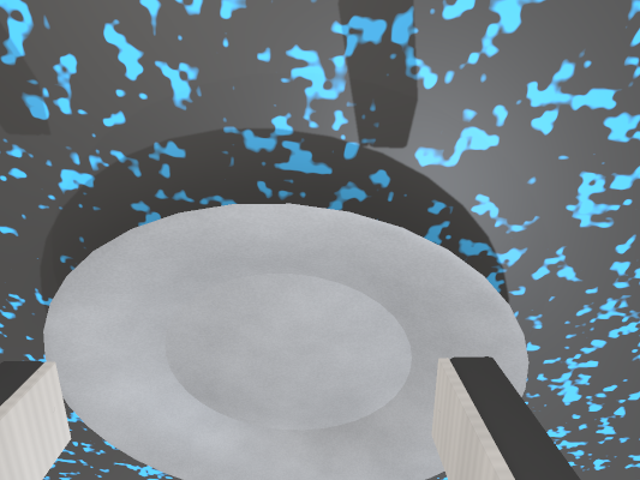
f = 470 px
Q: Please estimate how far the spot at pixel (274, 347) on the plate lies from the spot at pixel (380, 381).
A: 5 cm
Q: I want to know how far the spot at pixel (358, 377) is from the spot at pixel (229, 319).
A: 6 cm
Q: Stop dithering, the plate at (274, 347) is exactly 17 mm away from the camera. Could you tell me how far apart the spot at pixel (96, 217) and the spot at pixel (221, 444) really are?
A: 12 cm
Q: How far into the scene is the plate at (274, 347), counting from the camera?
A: It looks closer to 17 cm, so I'd double-check that 17 mm.
